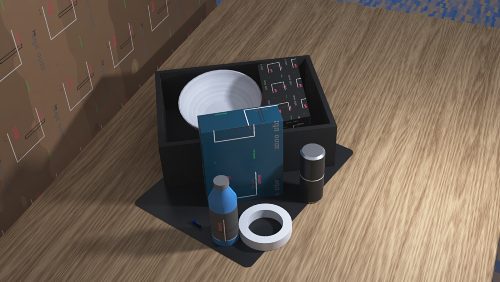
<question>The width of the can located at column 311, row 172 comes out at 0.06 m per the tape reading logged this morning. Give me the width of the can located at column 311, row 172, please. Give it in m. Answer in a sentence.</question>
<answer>The width of the can located at column 311, row 172 is 0.06 m.</answer>
